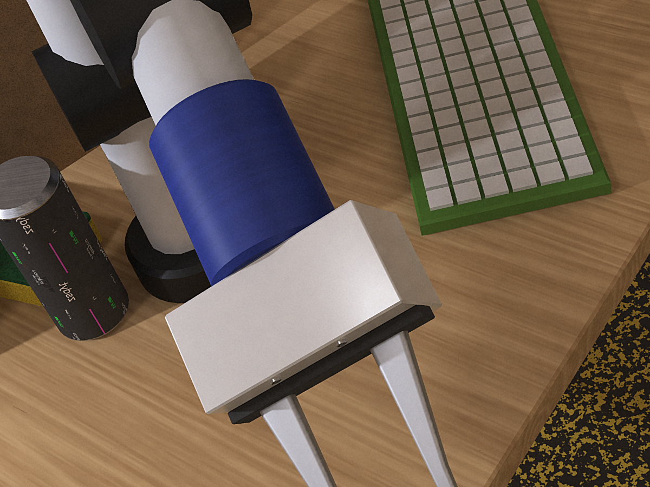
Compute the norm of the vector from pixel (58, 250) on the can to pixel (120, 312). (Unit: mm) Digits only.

83

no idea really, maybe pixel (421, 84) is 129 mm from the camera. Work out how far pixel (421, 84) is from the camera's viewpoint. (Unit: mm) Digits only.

830

